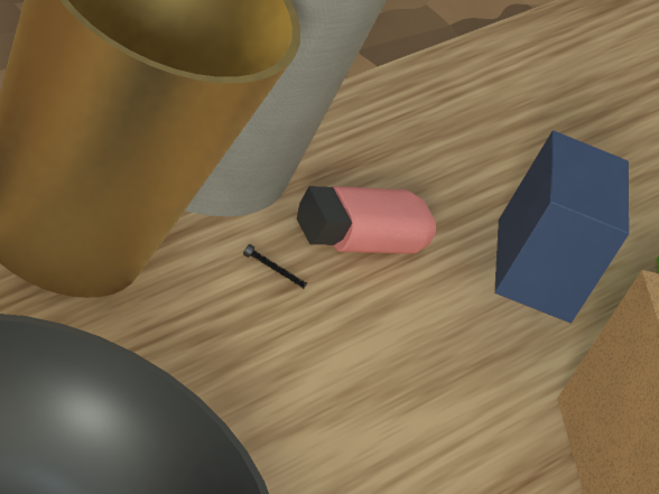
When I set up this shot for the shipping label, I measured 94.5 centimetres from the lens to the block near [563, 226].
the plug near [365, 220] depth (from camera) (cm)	93.9
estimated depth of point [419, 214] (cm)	95.3
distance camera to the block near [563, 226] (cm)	94.5
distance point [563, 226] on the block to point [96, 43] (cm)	21.2
